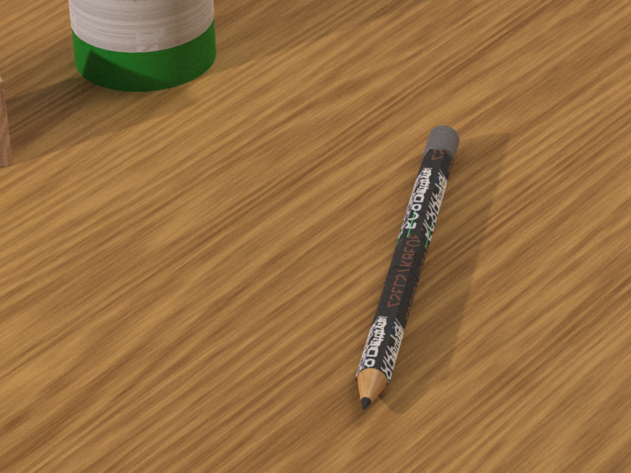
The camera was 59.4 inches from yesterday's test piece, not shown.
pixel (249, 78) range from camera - 37.6 inches
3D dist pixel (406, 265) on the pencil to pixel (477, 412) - 2.5 inches
